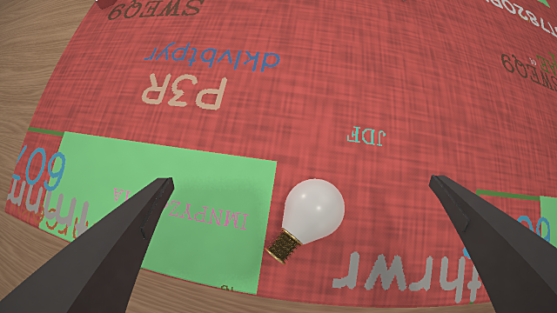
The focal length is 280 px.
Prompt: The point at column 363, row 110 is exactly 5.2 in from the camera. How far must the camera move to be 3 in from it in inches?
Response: That would be 2.2 in.

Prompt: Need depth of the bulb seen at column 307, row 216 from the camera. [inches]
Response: 3.7 in from the camera.

